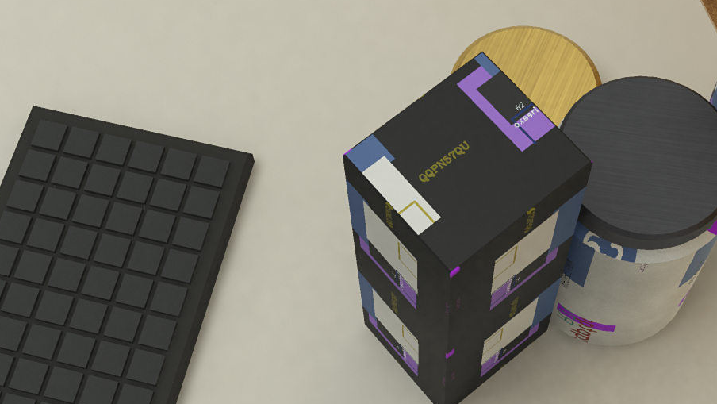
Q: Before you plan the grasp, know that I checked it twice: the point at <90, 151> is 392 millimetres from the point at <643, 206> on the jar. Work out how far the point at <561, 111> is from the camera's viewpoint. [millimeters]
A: 864
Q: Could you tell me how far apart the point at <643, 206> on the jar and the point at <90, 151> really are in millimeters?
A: 392
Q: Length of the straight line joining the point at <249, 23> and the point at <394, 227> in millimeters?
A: 367
